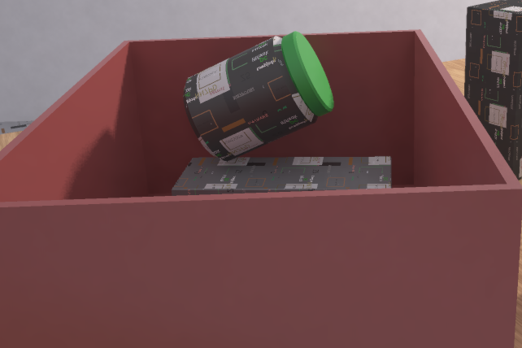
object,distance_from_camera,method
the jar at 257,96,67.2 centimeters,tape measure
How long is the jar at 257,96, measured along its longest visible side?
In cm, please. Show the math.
Distance from the camera = 67.2 cm, as given
Edge pixels: (193, 128), (321, 66)
Size in pixels = √((321 − 193)² + (128 − 66)²) = 142 px
Focal length ≈ 750 px
Physical size = distance from the camera × size in pixels ÷ focal length = 67.2 × 142 ÷ 750 = 12.7 cm
